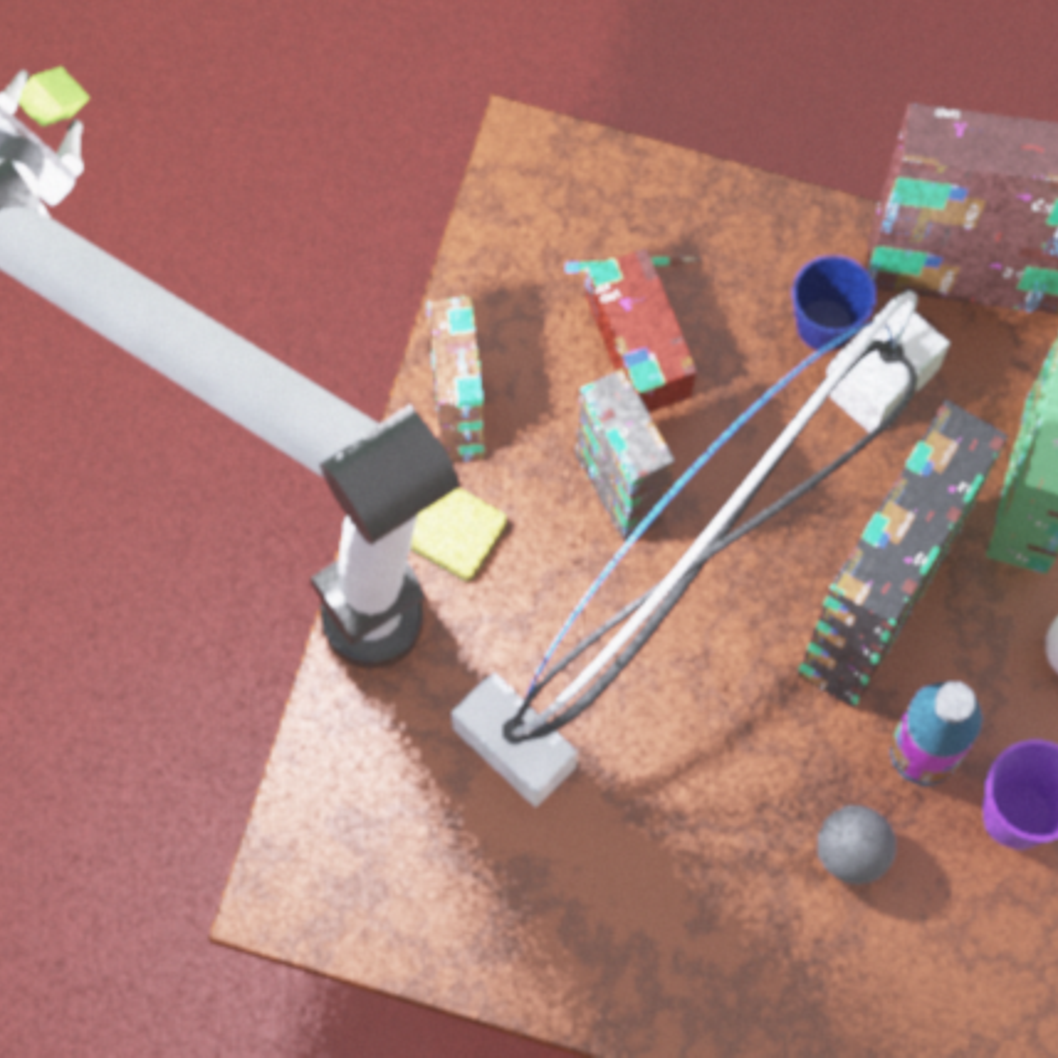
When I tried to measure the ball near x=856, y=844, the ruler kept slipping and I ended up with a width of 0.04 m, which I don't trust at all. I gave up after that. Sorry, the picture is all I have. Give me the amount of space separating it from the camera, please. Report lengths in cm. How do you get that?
Physical span ≈ 6.4 cm
Opposite edges: (819, 845), (896, 845)
Span in pixels = 896 - 819 = 77 px
Focal length ≈ 2970 px
Depth = focal length * physical span / span in pixels = 2970 * 6.4 / 77 = 246.9 cm
